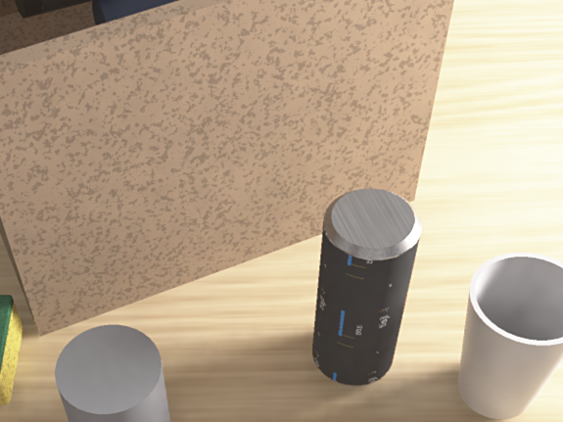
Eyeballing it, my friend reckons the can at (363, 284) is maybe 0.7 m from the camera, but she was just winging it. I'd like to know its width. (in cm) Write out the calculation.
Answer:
Depth ≈ 50.8 cm
Opposite edges: (318, 282), (407, 291)
Span in the image = √((407 - 318)² + (291 - 282)²) = 89 px
Focal length ≈ 880 px
Real span = depth × span in the image / focal length = 50.8 × 89 / 880 = 5.1 cm
